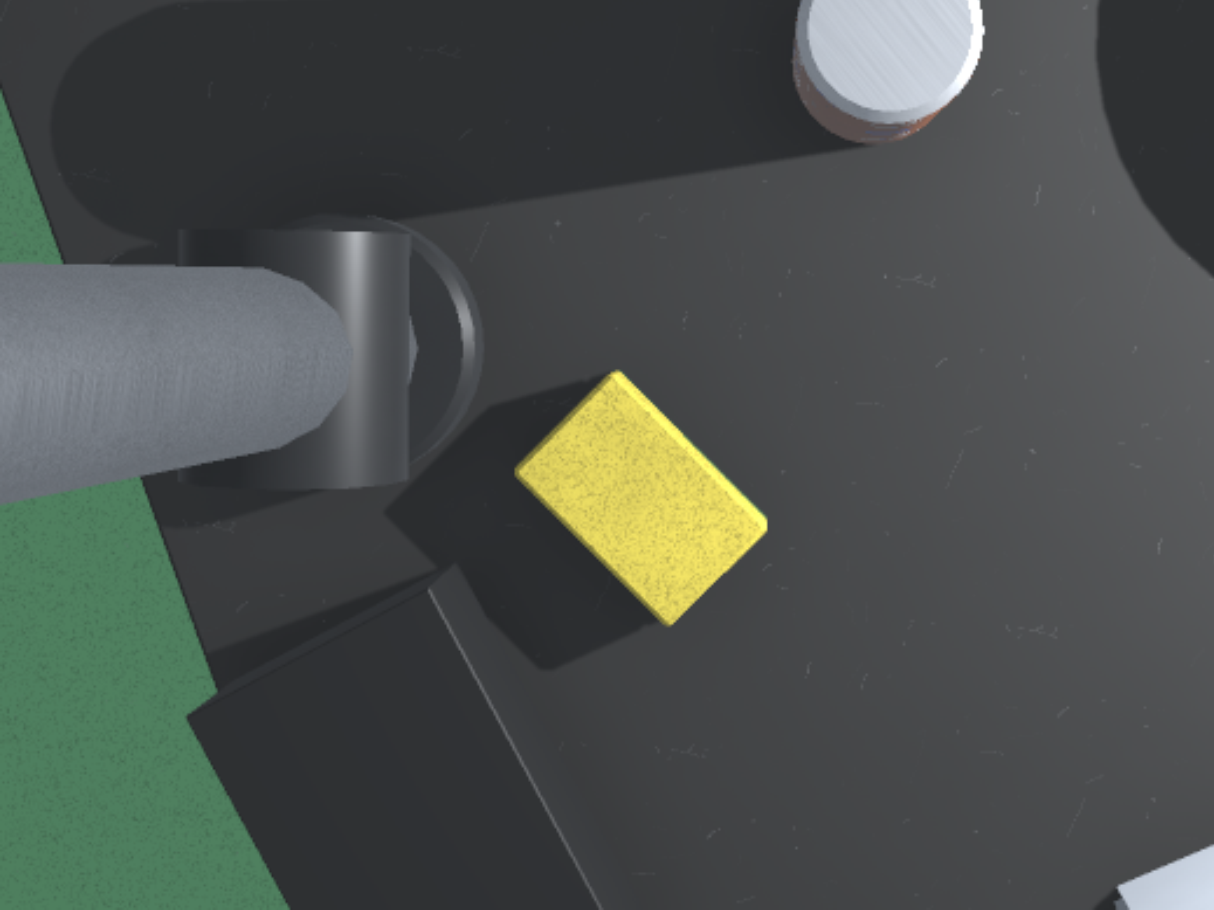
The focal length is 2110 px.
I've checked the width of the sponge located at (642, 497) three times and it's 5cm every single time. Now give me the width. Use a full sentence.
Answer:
For the sponge located at (642, 497), the width is 5cm.
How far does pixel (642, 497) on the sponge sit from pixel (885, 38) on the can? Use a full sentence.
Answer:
Pixel (885, 38) on the can and pixel (642, 497) on the sponge are 18.3cm apart.
